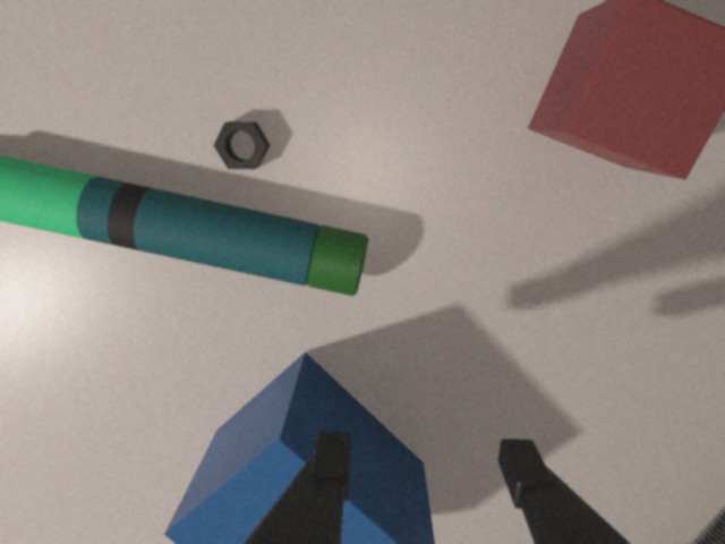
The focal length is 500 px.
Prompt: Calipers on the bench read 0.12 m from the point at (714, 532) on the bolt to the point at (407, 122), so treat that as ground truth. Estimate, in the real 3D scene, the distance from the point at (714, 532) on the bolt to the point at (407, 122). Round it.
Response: 0.12 m.

